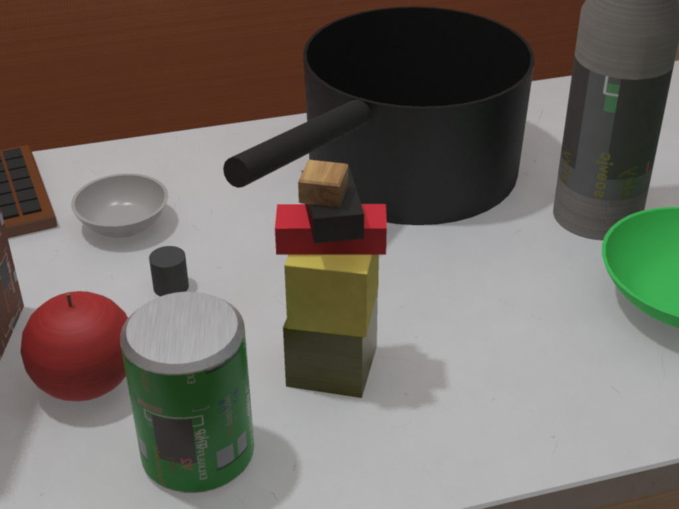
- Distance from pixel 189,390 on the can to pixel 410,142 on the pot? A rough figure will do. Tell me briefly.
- roughly 33 cm
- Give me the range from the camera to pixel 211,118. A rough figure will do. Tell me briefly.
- Around 126 cm.
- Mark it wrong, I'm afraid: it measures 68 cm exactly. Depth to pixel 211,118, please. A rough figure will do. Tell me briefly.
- 68 cm from the camera.
